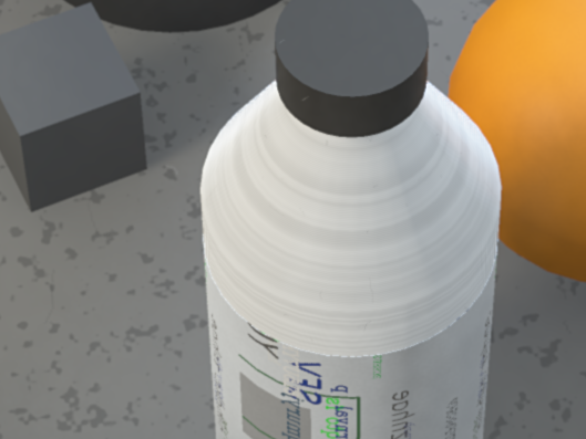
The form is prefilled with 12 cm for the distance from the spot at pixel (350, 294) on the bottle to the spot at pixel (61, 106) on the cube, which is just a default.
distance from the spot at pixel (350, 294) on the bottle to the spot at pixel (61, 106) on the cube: 16 cm.
